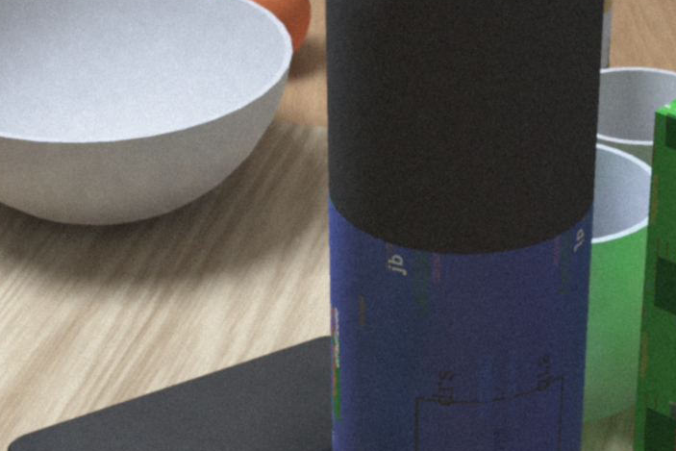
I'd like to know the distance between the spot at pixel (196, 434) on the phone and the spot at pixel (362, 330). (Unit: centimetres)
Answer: 16 cm
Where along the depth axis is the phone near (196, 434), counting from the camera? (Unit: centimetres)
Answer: 85.7 cm
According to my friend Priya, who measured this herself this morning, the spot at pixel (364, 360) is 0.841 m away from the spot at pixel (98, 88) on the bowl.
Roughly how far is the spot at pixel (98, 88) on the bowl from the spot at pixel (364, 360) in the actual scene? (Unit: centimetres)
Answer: 84.1 cm
